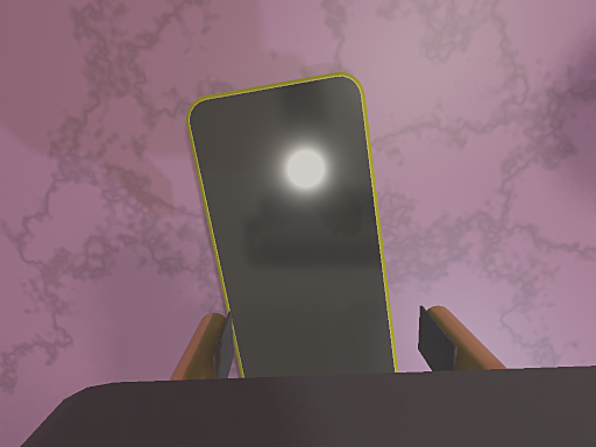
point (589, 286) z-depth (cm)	16.4
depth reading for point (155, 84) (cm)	15.1
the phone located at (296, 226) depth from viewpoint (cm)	15.3
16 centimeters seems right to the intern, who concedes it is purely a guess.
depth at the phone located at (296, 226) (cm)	15.3
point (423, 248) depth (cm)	16.2
